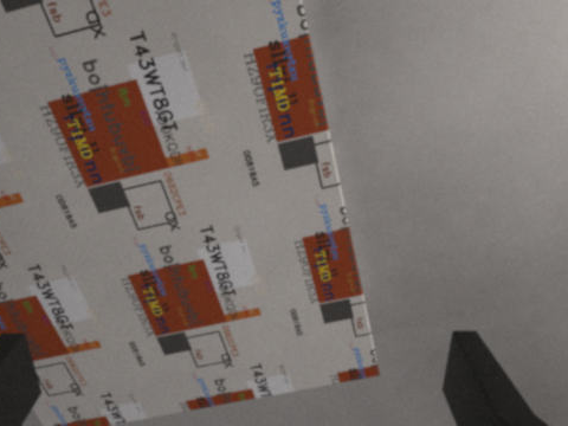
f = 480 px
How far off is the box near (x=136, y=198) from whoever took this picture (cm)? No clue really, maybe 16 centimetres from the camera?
20.8 centimetres

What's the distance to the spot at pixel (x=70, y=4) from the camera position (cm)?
17.4 centimetres

